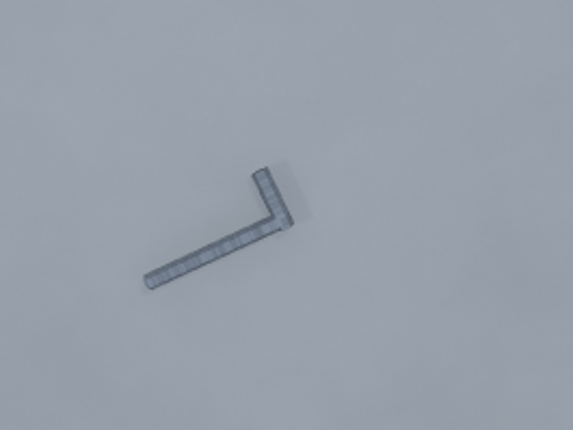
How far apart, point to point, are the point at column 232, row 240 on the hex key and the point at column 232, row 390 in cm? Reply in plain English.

As the crow flies, the point at column 232, row 240 on the hex key to the point at column 232, row 390 is 5.7 cm.

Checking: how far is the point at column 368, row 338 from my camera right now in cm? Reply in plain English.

The range from the camera to the point at column 368, row 338 is 27.8 cm.

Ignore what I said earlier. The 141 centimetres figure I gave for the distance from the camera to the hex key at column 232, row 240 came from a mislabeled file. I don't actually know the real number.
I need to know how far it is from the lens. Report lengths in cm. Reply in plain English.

Relative to the camera, the hex key at column 232, row 240 sits at a depth of 26.5 cm.

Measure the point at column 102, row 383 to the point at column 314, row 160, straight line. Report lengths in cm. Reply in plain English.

The segment joining the point at column 102, row 383 and the point at column 314, row 160 has a length of 11.1 cm.

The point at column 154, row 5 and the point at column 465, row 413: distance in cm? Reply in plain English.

Taking depth into account, the point at column 154, row 5 and the point at column 465, row 413 are 17.7 cm apart.

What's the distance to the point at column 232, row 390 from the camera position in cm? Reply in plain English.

Measured from the camera, the point at column 232, row 390 is 28.1 cm away.

